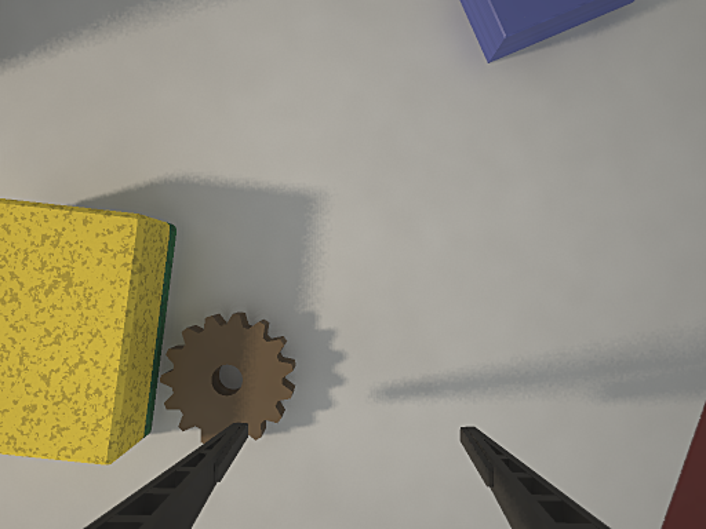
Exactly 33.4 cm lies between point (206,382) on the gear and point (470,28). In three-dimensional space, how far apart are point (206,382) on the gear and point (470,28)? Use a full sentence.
The Euclidean distance from point (206,382) on the gear to point (470,28) measures 33.4 cm.
